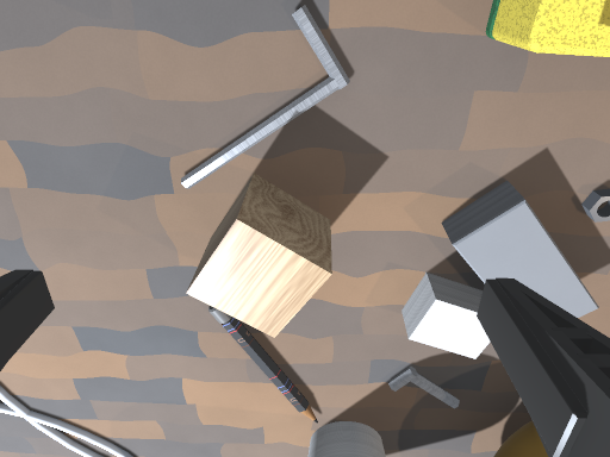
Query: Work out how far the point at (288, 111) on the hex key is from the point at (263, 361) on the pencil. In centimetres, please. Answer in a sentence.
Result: They're about 14.4 cm apart.
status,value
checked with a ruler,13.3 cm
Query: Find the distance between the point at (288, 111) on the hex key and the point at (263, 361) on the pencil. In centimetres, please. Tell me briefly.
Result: Straight line: 13.3 cm.
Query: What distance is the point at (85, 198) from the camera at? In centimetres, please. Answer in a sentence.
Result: The camera is 18.1 cm from the point at (85, 198).
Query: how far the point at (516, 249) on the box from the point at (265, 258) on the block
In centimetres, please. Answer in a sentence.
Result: It comes to 10 cm.
